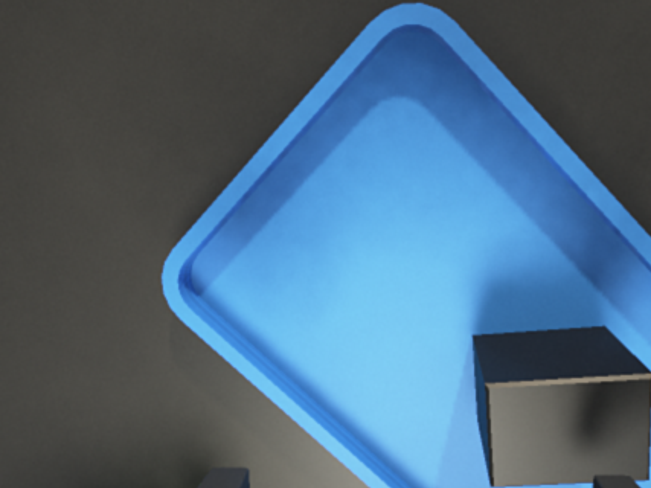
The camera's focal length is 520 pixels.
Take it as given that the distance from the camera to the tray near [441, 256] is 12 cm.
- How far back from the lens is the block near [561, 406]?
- 9.3 cm.
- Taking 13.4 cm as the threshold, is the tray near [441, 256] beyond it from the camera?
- No.
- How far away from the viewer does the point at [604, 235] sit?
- 11.2 cm.
